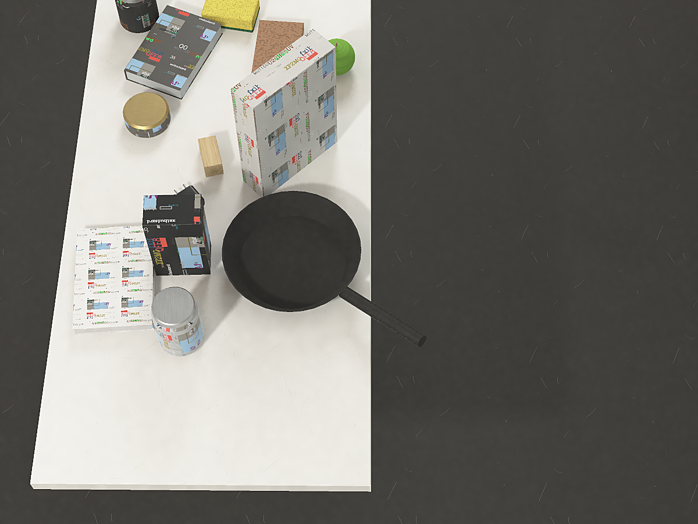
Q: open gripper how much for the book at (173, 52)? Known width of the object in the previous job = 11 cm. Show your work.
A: Distance ≈ 238.4 cm
Edge pixels: (147, 35), (200, 68)
Size in pixels = √((200 − 147)² + (68 − 35)²) = 62 px
Focal length ≈ 1250 px
Real size = distance × size in pixels / focal length = 238.4 × 62 / 1250 = 11.8 cm
